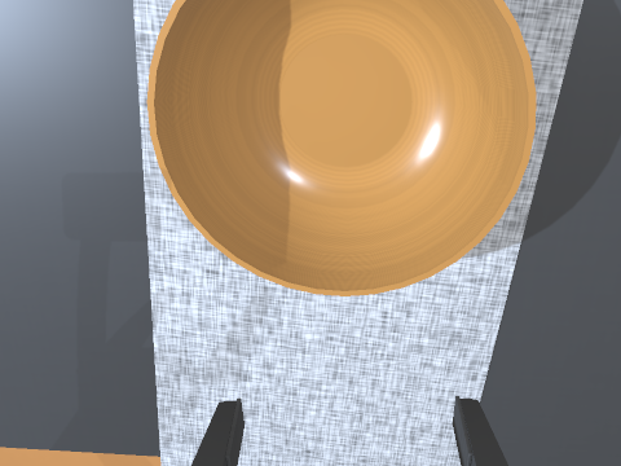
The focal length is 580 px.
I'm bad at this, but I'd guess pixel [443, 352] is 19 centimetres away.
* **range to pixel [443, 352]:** 35.5 centimetres
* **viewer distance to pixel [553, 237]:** 31.4 centimetres
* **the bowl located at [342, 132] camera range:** 29.8 centimetres
